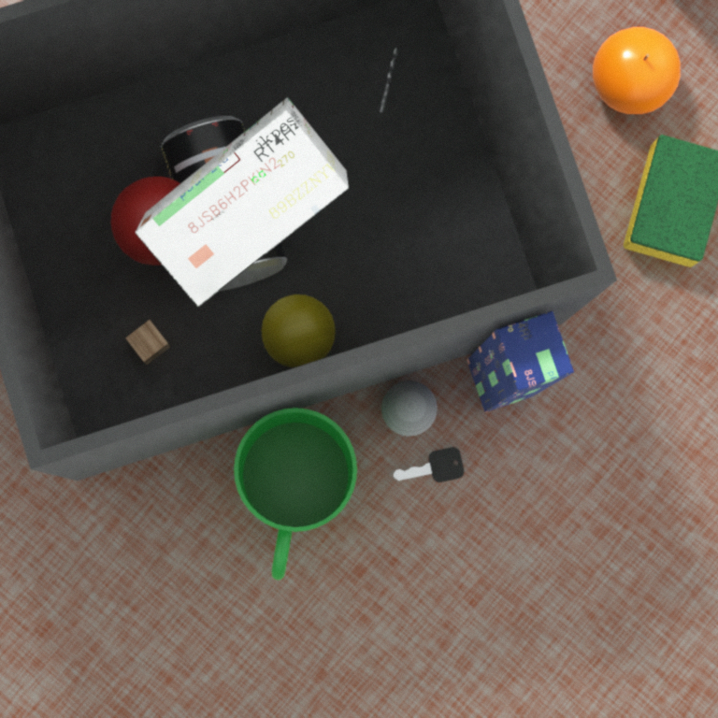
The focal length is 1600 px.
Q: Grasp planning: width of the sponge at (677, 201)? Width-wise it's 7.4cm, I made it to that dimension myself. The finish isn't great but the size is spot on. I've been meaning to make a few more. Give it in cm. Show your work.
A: True span ~ 7.4 cm (given)
No estimate is needed, so the answer is 7.4 cm.
